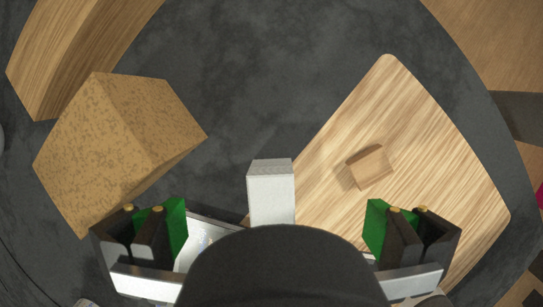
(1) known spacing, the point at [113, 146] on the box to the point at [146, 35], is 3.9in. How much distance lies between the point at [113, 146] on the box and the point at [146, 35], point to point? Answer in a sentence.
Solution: You said it's 3.9in.
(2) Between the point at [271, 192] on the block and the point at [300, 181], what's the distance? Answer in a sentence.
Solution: I get 1.6in.
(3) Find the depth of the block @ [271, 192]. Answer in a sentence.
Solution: The depth is 4.9in.
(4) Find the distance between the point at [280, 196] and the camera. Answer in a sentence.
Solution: The depth is 4.9in.
